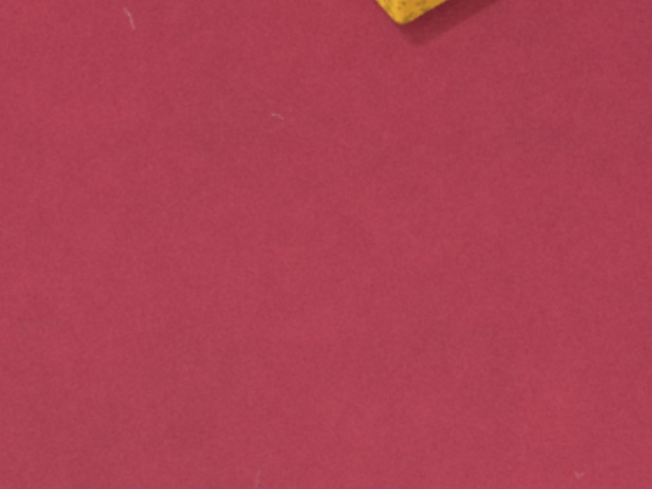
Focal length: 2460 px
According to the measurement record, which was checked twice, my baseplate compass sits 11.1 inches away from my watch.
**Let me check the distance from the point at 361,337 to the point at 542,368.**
2.2 inches.

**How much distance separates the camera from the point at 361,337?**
29.3 inches.

